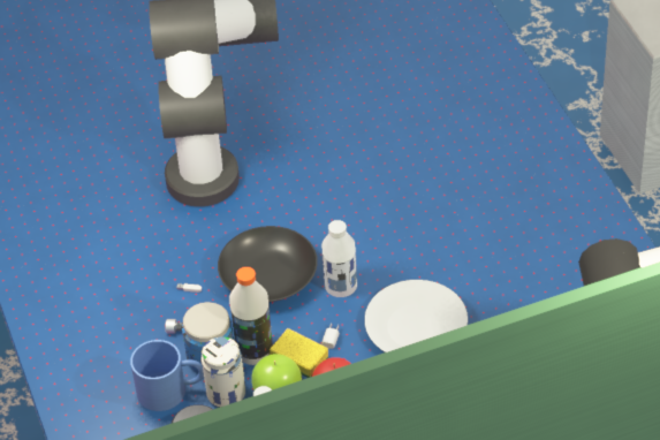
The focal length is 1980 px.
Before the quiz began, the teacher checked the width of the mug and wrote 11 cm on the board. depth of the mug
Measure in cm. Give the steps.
Real size ≈ 11.0 cm (from the question)
Endpoints: (135, 350), (183, 395)
Size in the image = sqrt((183 - 135)^2 + (395 - 350)^2) = 66 px
Distance = focal length * real size / size in the image = 1980 * 11.0 / 66 = 330.0 cm
